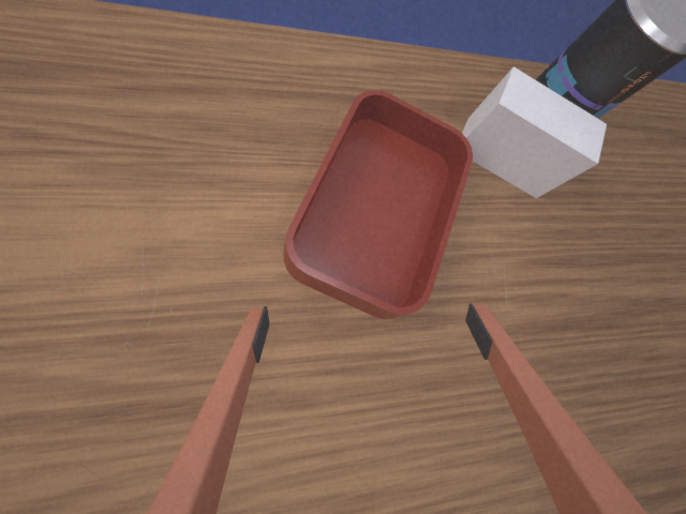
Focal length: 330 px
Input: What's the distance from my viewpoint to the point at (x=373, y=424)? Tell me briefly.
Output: The point at (x=373, y=424) sits 0.228 metres from the camera.
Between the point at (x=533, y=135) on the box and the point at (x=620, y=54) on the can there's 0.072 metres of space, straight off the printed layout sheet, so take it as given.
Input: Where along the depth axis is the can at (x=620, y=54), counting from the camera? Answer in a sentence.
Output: In camera coordinates, the can at (x=620, y=54) has a depth of 0.229 metres.
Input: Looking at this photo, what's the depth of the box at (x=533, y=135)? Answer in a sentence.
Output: The distance from the camera to the box at (x=533, y=135) is 0.25 metres.
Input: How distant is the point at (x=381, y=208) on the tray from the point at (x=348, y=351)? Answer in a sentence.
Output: The direct distance between the point at (x=381, y=208) on the tray and the point at (x=348, y=351) works out to 0.113 metres.
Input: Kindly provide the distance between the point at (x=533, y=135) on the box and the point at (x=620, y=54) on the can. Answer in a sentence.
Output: As the crow flies, the point at (x=533, y=135) on the box to the point at (x=620, y=54) on the can is 0.072 metres.
